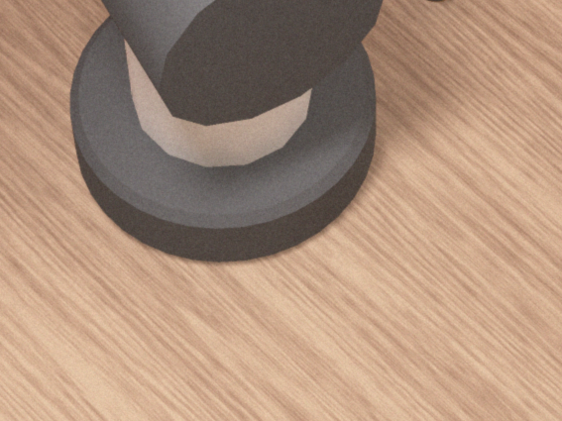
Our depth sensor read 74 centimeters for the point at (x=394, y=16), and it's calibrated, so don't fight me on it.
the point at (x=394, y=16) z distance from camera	74 centimeters
